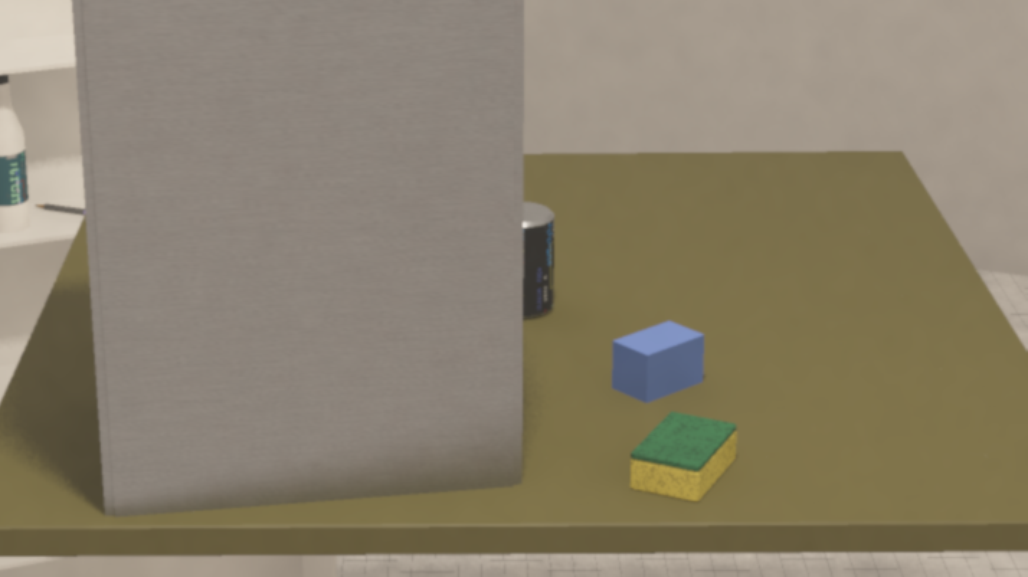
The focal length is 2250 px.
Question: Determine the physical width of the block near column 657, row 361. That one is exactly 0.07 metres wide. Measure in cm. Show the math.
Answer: Physical span ≈ 7.0 cm (your figure)
There's nothing to calculate: the width is 7.0 cm.
